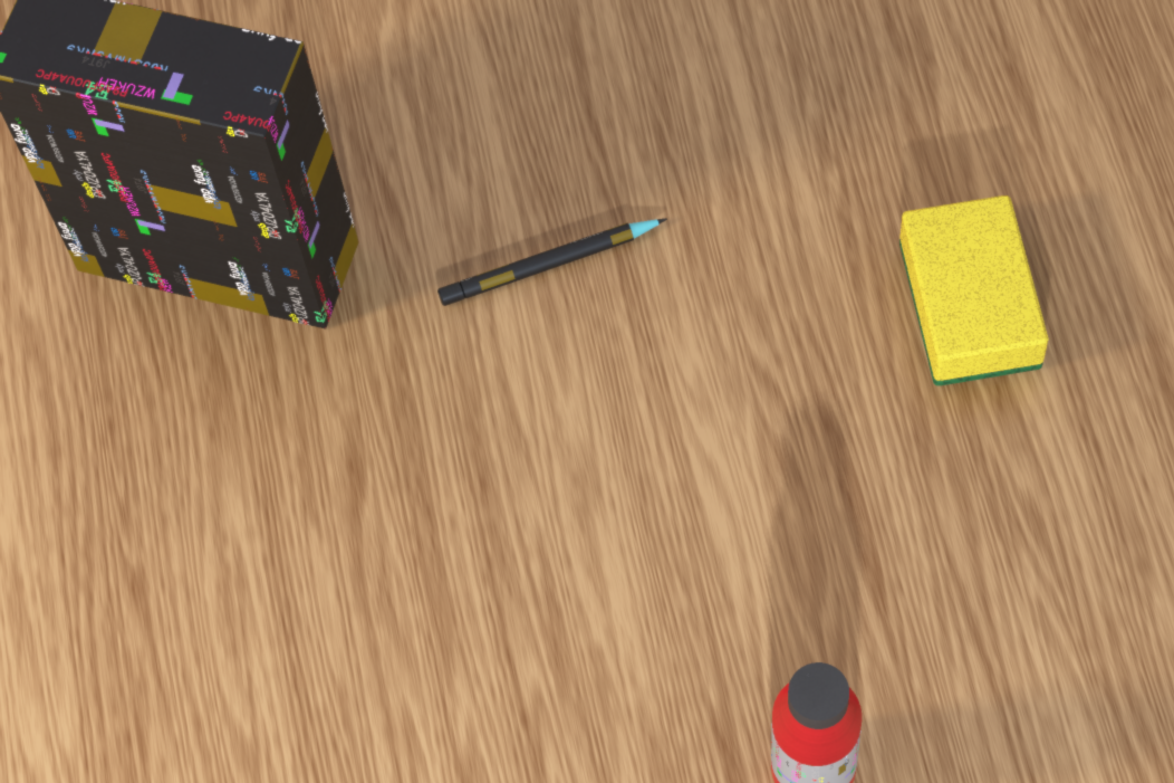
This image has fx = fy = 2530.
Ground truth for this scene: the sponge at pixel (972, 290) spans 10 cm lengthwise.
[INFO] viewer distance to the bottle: 121 cm
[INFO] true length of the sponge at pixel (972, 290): 10 cm
